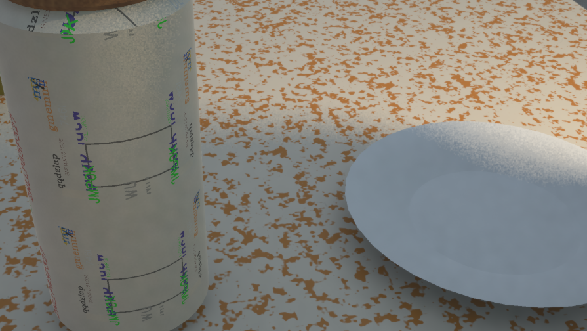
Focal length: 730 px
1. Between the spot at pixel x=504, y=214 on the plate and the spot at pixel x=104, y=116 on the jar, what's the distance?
around 212mm
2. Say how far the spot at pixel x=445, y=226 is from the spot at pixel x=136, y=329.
around 154mm
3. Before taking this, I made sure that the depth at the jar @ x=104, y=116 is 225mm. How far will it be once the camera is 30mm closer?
195mm
